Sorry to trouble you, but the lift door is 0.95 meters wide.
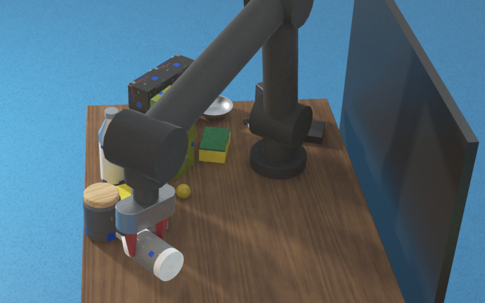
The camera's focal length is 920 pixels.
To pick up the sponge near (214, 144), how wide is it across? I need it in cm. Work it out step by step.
Depth ≈ 217.7 cm
Edges: (200, 143), (228, 146)
Apparent size = √((228 - 200)² + (146 - 143)²) = 28 px
Real size = depth · apparent size / focal length = 217.7 · 28 / 920 = 6.6 cm
